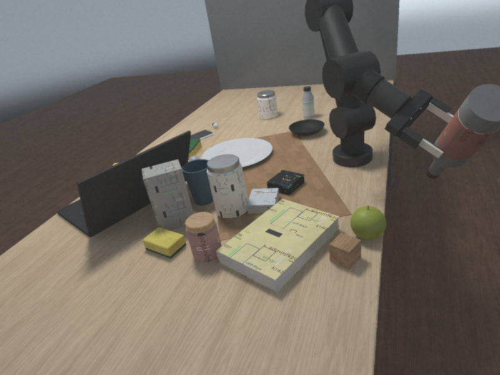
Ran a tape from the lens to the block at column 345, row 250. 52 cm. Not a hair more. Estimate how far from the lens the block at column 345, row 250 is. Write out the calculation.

Depth ≈ 52.0 cm (from the question)
There's nothing to calculate: the depth is 52.0 cm.
